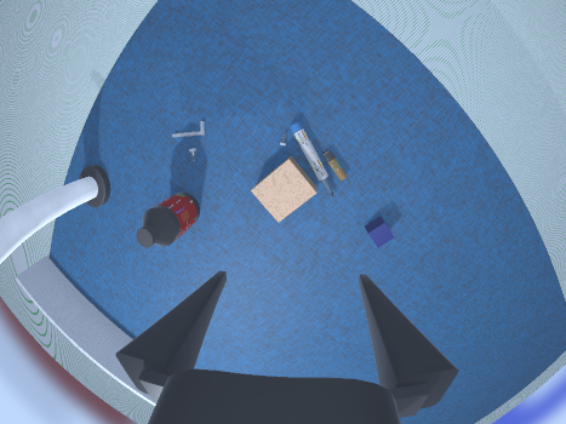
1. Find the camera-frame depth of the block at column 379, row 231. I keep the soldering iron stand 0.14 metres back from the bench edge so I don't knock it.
Depth: 0.408 metres.
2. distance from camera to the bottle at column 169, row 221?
Close to 0.369 metres.
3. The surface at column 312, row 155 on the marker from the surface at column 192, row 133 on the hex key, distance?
Close to 0.206 metres.
